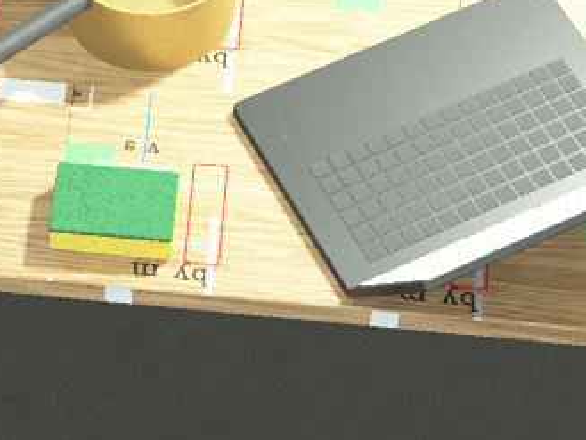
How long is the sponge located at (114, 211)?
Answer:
11 cm.
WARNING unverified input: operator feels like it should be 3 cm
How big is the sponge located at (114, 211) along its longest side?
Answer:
11 cm.
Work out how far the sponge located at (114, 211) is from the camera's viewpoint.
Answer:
226 cm.
